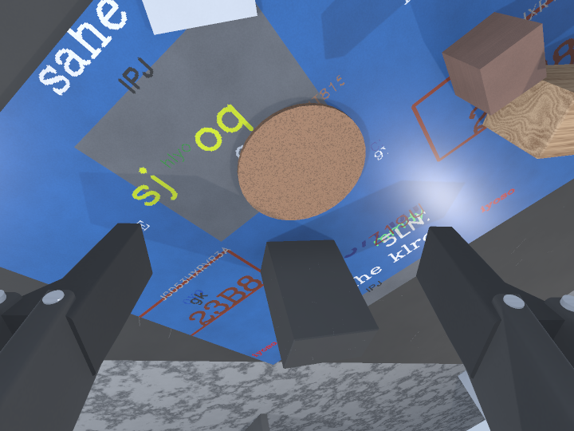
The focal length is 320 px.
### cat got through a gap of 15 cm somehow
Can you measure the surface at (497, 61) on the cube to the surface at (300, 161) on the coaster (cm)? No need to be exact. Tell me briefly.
They're about 12 cm apart.

